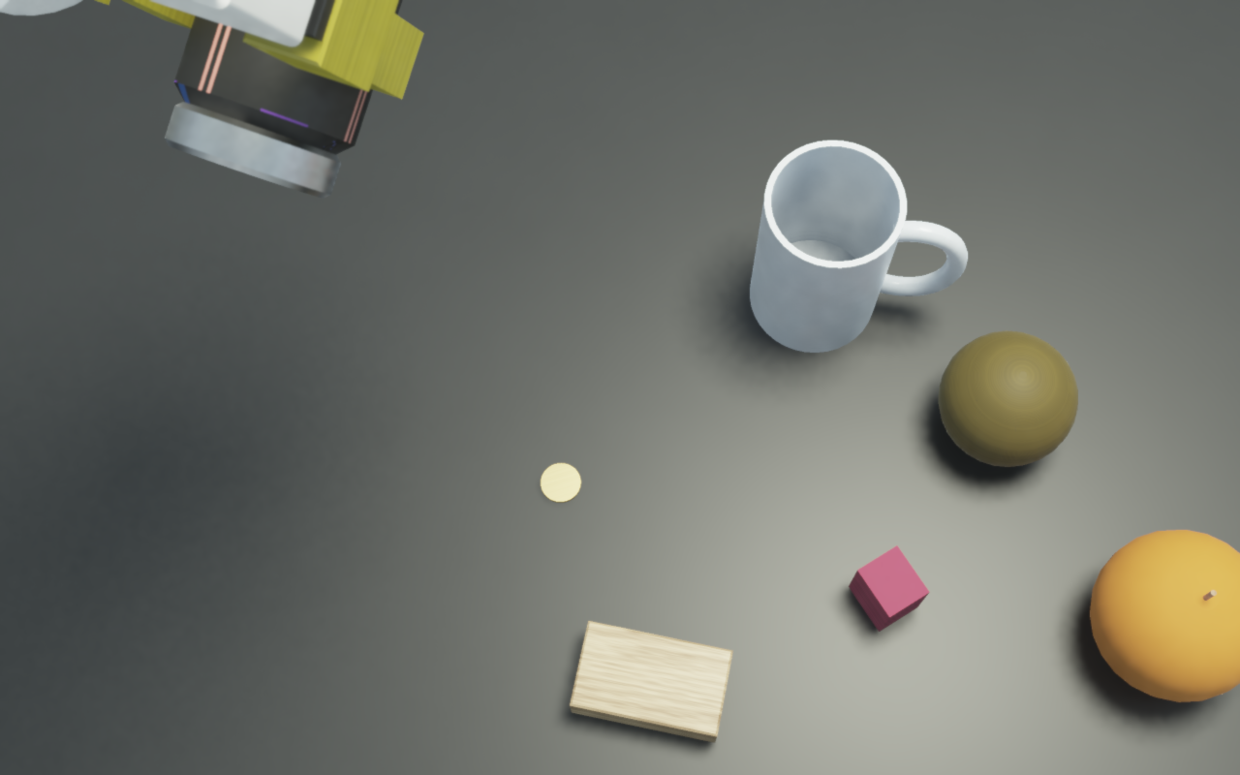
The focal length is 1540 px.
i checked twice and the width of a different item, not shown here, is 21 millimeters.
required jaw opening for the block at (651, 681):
43 millimeters
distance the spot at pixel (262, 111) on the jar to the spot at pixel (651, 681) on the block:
353 millimeters
